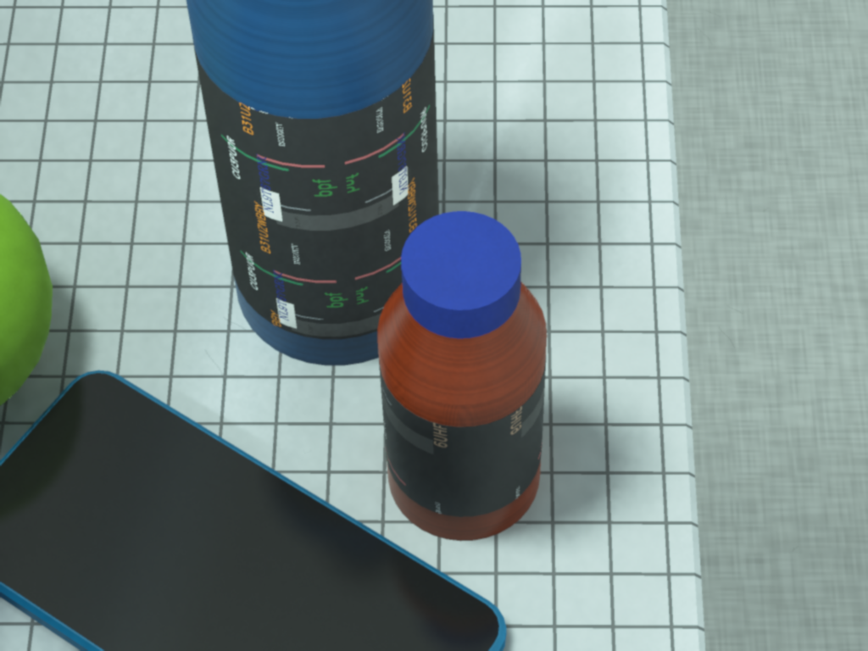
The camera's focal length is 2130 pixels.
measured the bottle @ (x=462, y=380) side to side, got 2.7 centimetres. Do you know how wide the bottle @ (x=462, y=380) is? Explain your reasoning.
True size ≈ 2.7 cm (given)
So the width is 2.7 cm.
